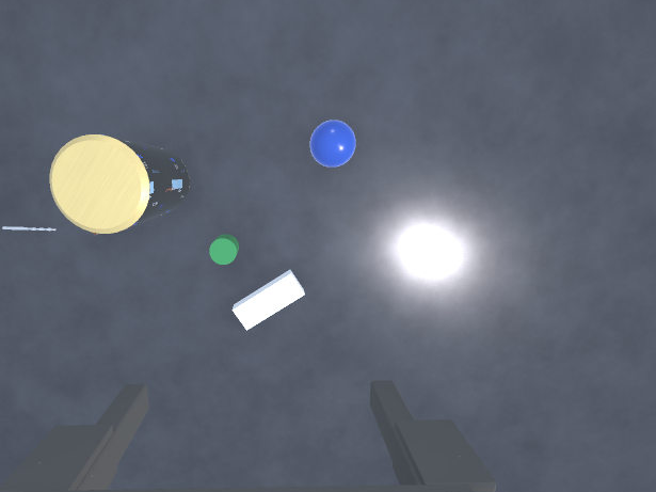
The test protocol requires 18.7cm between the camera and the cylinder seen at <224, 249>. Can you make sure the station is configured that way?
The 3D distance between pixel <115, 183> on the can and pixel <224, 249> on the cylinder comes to 13.2cm.
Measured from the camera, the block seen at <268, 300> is 35.2cm away.
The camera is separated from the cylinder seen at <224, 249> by 32.5cm.
